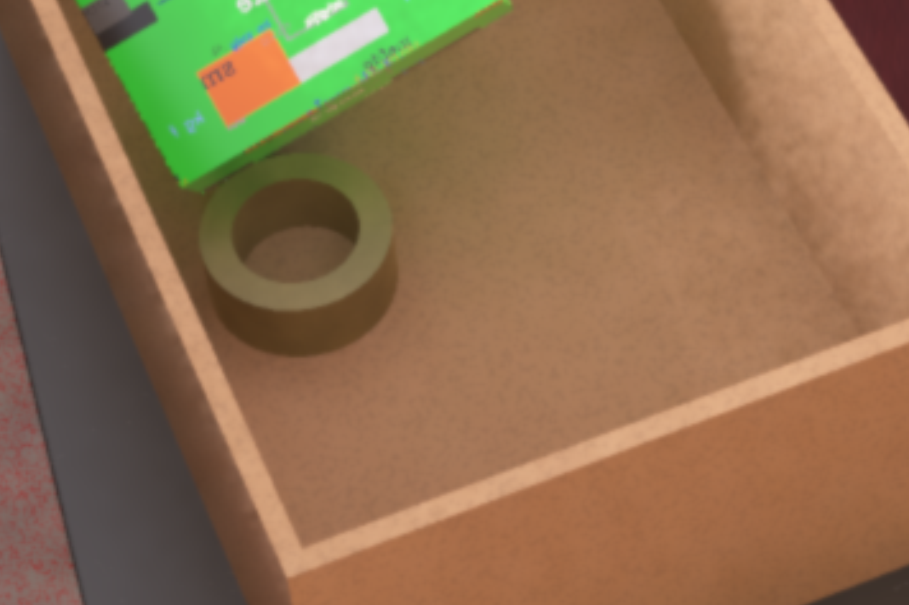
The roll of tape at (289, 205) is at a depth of 2.2 m.
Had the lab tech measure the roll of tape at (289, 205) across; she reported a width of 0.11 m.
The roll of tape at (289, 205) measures 0.11 m across.
